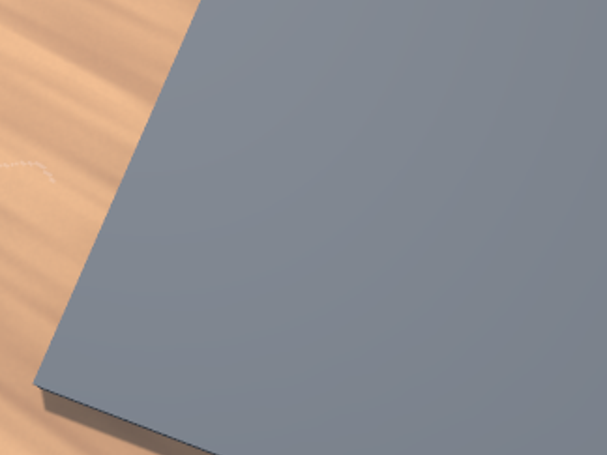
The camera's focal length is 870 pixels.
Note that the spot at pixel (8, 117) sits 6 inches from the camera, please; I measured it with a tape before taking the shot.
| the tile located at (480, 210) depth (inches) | 5 |
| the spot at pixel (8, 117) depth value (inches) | 6 |
